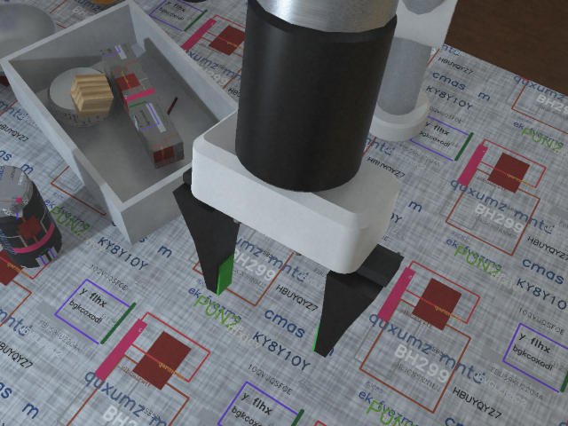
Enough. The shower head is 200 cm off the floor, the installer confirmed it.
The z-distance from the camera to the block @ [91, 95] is 80.5 cm.
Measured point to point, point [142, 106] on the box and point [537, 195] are 52.4 cm apart.
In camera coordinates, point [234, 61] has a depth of 95.1 cm.
